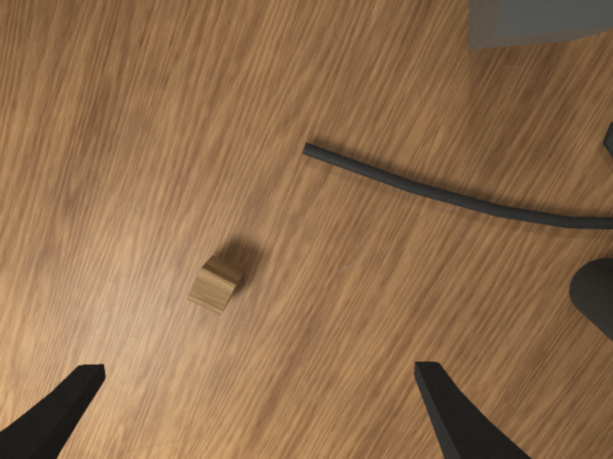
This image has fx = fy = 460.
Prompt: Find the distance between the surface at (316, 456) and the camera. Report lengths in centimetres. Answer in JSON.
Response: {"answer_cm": 30.6}

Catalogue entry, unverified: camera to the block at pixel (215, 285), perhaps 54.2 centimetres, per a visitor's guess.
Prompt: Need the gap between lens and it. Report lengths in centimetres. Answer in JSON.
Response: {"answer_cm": 25.6}

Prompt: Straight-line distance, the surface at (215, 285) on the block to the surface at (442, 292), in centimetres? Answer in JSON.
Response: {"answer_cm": 12.9}

